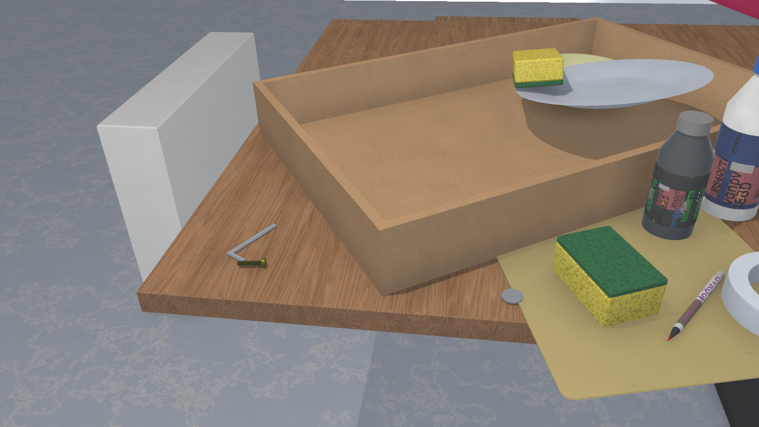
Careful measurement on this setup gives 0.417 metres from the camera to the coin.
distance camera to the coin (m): 0.417
